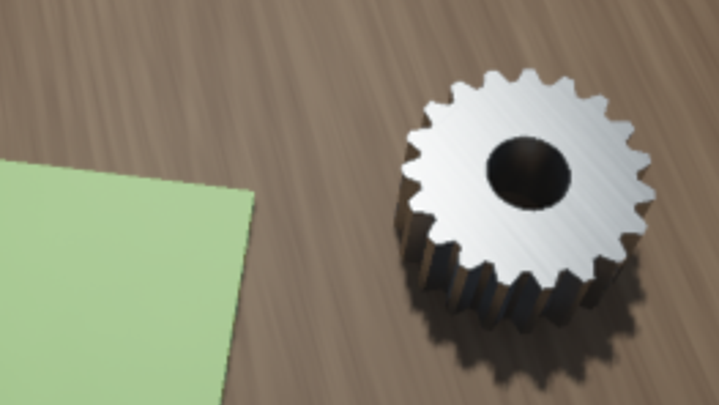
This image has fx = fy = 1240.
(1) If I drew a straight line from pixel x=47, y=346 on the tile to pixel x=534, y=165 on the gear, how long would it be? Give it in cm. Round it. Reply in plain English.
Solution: Straight-line distance, pixel x=47, y=346 on the tile to pixel x=534, y=165 on the gear: 9 centimeters.
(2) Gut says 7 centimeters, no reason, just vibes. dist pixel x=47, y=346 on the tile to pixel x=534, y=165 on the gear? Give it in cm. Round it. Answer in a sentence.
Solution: The segment joining pixel x=47, y=346 on the tile and pixel x=534, y=165 on the gear has a length of 9 centimeters.
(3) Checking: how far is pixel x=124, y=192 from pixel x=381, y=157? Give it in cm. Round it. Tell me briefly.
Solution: Pixel x=124, y=192 and pixel x=381, y=157 are 5 centimeters apart.
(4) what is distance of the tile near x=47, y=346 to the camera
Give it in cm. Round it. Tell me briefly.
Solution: The tile near x=47, y=346 is at a depth of 20 centimeters.
